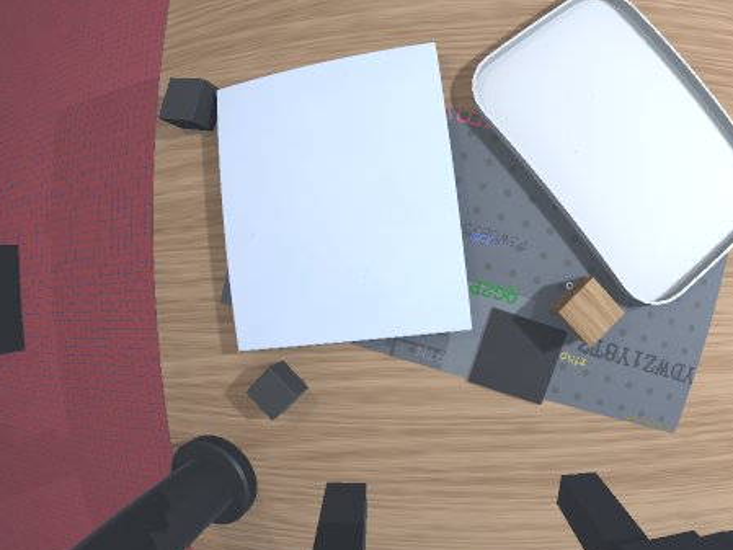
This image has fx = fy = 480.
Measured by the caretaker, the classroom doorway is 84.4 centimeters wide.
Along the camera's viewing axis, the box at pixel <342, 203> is 37.6 centimeters out.
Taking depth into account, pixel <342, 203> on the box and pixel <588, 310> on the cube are 20.5 centimeters apart.
